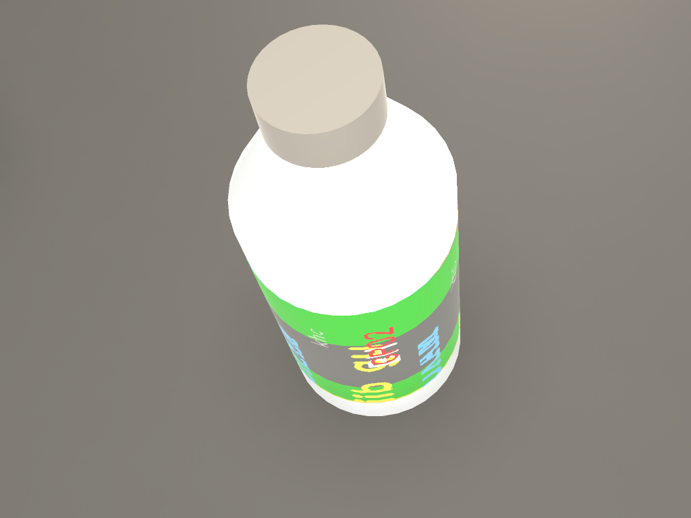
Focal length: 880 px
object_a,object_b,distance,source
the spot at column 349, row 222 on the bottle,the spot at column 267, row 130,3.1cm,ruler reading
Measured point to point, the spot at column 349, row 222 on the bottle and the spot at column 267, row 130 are 3.1cm apart.
